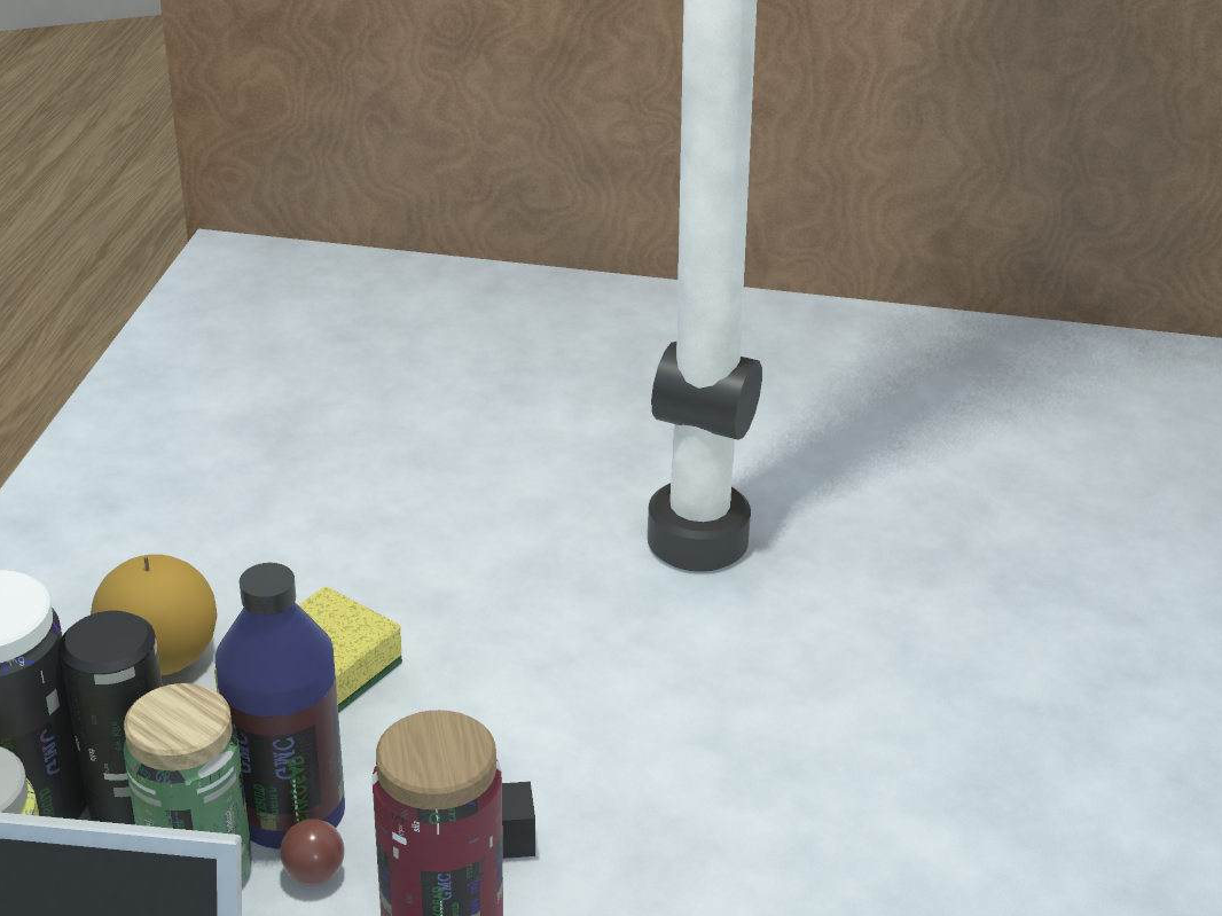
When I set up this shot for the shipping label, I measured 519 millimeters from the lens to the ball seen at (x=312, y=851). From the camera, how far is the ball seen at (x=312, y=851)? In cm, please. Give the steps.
Depth = 51.9 cm (your figure)
Answer: 51.9 cm
